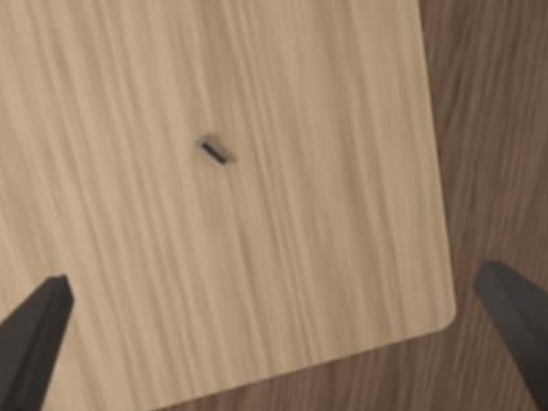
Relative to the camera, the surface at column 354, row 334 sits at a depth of 412 mm.
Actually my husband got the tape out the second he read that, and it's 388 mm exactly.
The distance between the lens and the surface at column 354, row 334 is 388 mm.
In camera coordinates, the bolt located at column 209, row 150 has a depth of 325 mm.
